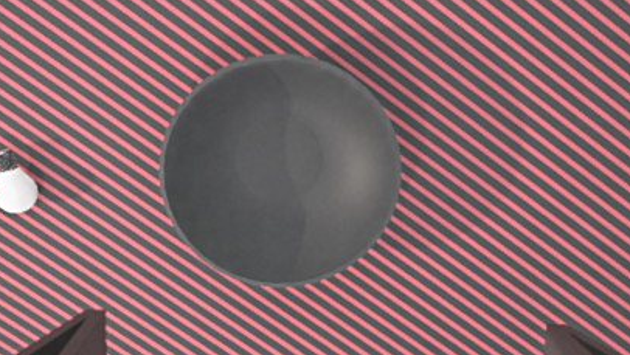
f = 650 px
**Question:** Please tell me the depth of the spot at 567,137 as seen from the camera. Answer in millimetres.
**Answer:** Approx. 458 millimetres

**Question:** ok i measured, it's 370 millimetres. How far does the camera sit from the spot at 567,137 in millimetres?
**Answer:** 370 millimetres

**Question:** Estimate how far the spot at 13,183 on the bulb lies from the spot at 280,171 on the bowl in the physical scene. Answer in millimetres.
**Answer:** Approx. 145 millimetres

